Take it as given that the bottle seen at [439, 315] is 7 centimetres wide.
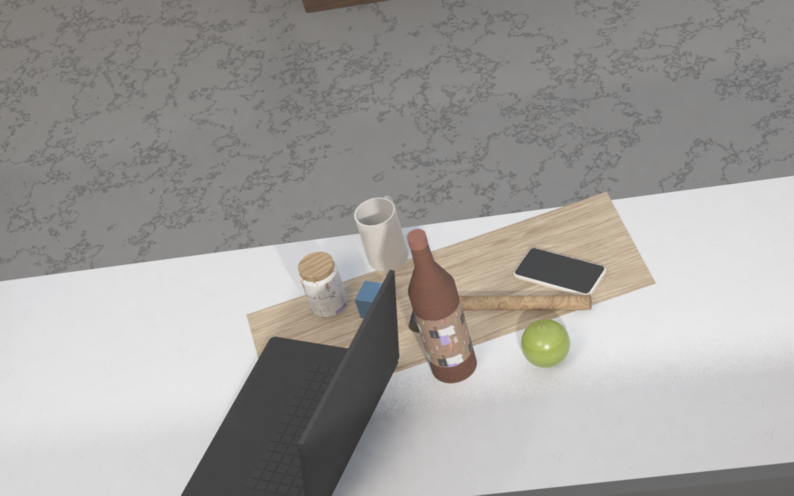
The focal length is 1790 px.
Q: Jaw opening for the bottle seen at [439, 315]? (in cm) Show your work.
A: Actual span ~ 7.0 cm, as given
There's nothing to calculate: the width is 7.0 cm.
